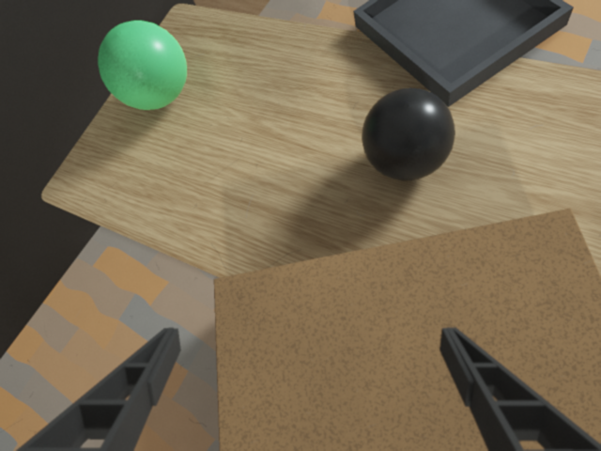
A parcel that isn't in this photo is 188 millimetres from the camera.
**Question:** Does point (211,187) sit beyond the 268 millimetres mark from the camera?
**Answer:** yep

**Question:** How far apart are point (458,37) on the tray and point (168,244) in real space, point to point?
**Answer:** 264 millimetres

